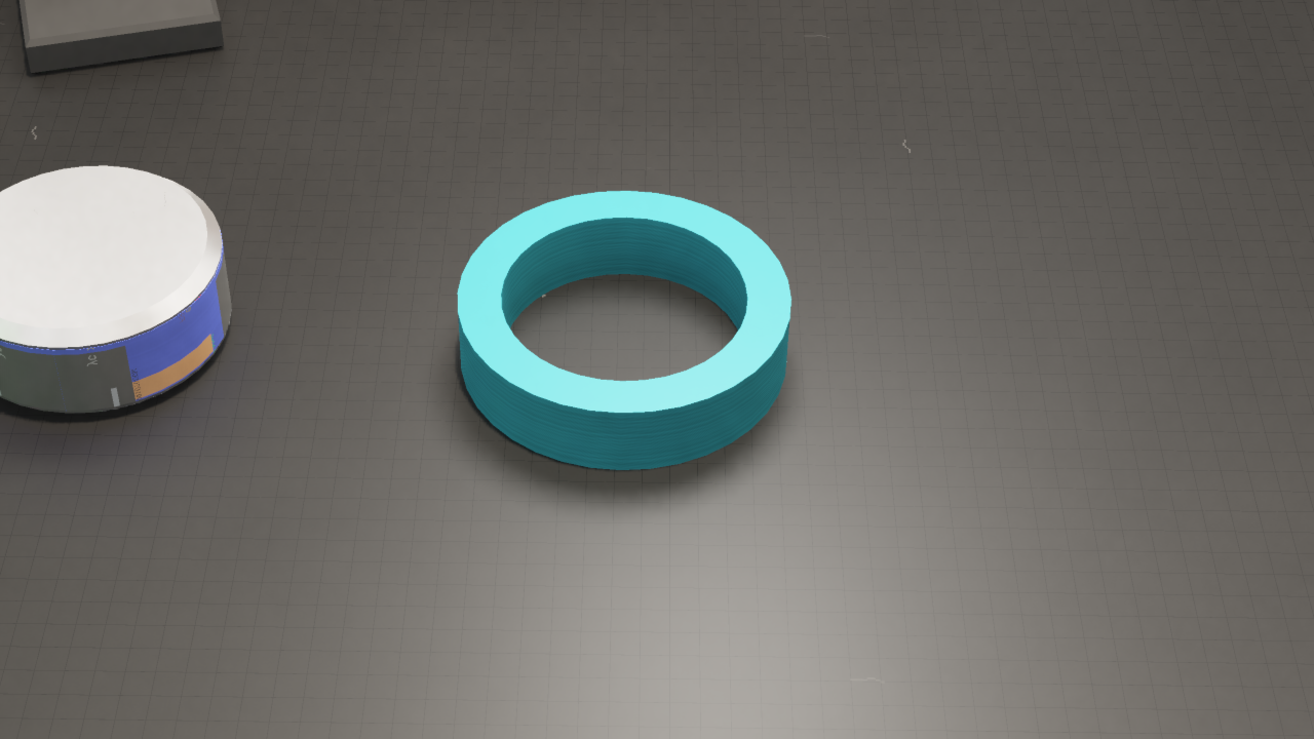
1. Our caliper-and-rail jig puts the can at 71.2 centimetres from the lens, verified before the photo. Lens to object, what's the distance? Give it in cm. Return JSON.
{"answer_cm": 71.2}
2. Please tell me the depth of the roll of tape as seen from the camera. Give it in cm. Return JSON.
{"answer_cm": 69.4}
